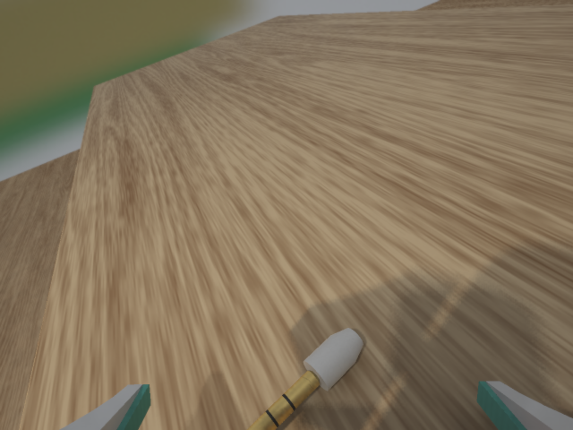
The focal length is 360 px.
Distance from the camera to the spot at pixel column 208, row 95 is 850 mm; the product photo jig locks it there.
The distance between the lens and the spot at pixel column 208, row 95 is 850 mm.
